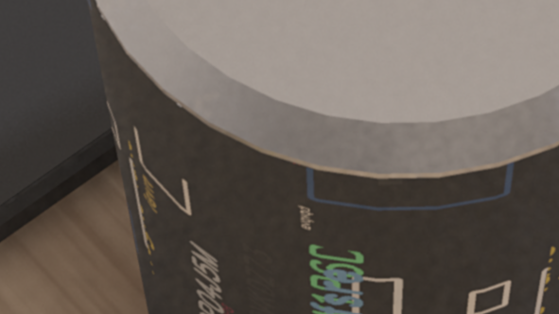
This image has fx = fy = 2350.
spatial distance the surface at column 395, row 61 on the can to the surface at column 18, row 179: 12.2 cm
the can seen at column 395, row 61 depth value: 25 cm
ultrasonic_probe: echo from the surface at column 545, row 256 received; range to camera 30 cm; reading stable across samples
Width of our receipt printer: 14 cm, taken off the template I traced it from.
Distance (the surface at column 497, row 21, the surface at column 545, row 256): 4 cm
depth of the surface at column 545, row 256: 30 cm
